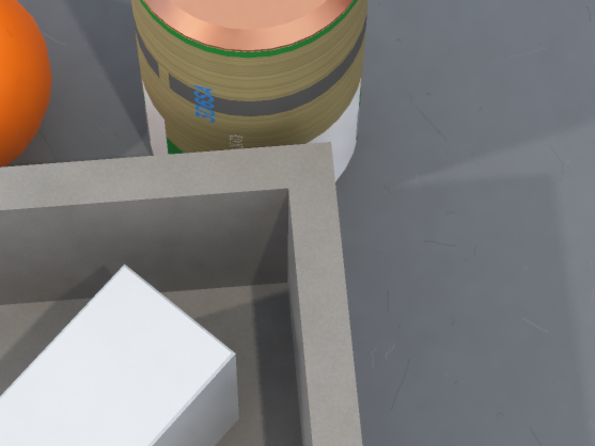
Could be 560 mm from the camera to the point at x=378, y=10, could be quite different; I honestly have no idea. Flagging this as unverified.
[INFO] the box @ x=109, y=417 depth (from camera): 601 mm.
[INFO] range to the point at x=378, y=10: 720 mm.
